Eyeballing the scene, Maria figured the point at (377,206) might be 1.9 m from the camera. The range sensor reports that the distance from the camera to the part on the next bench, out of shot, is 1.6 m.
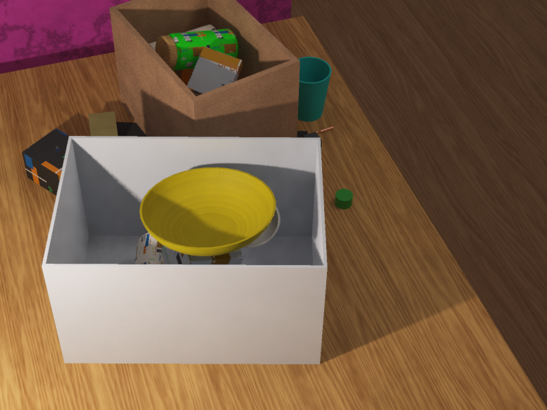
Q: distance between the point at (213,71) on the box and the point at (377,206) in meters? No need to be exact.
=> 0.4 m
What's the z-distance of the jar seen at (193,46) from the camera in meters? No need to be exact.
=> 1.7 m
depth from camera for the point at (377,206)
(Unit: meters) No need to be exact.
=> 1.7 m
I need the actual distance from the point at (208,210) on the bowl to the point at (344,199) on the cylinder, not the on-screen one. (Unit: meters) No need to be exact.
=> 0.3 m
